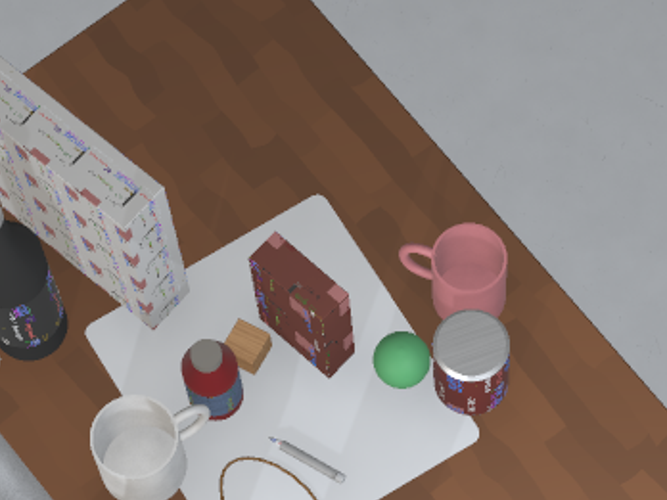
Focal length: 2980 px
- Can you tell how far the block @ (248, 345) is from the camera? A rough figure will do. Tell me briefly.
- The z-distance from the camera to the block @ (248, 345) is 2.9 meters.
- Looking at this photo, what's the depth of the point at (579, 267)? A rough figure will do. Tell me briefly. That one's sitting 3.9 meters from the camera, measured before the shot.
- The point at (579, 267) is at a depth of 3.9 meters.
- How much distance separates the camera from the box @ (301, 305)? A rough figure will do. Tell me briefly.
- The z-distance from the camera to the box @ (301, 305) is 2.8 meters.
